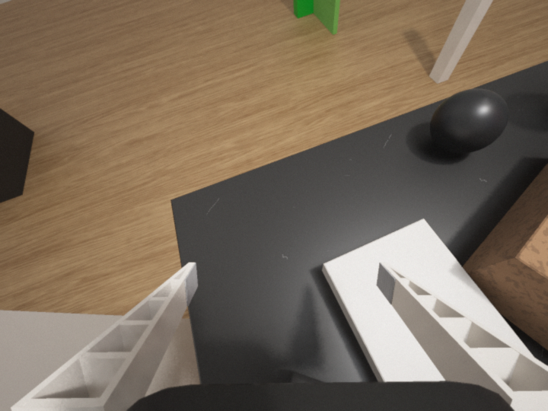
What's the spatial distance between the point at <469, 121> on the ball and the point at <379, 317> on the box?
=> 0.177 m.
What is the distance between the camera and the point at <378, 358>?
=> 0.154 m.
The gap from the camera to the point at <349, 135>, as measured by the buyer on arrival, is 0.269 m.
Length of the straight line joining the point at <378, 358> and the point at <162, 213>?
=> 1.295 m.
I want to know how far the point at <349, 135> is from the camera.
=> 0.269 m.
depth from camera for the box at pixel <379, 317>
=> 0.164 m.
